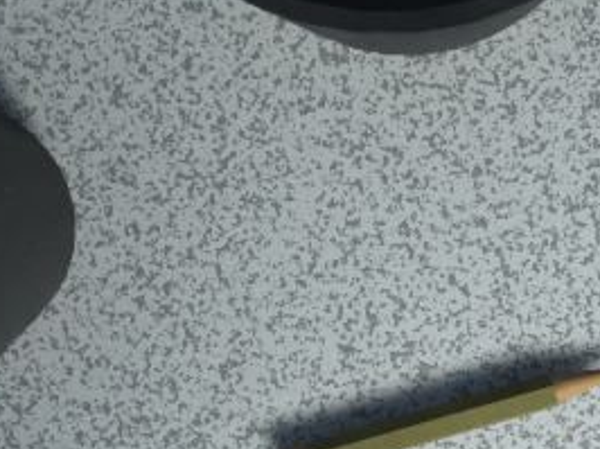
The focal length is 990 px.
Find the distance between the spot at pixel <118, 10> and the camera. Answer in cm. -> 23.3
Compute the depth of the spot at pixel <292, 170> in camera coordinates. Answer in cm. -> 23.3
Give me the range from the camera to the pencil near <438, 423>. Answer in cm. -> 22.9
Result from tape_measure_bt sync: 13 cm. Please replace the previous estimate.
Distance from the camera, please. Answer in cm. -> 13
